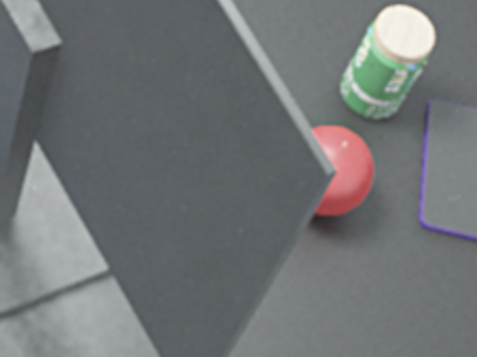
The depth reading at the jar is 154 centimetres.
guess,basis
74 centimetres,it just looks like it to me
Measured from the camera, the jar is 154 centimetres away.
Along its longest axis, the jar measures 12 centimetres.
